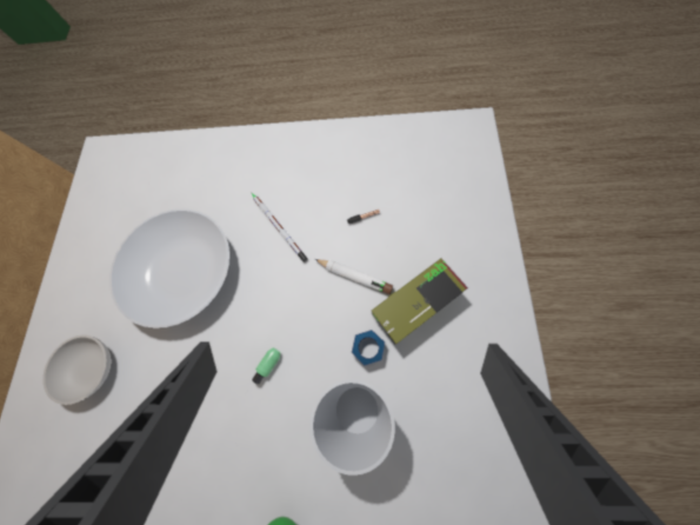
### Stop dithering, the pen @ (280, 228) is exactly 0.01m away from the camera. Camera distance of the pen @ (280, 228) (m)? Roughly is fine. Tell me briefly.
0.01m can't be right. It looks like about 0.44m.

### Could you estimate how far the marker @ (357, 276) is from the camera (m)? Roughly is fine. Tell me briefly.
It's 0.4m away.

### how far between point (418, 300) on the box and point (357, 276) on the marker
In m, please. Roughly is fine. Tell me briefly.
Looks like 0.09m.

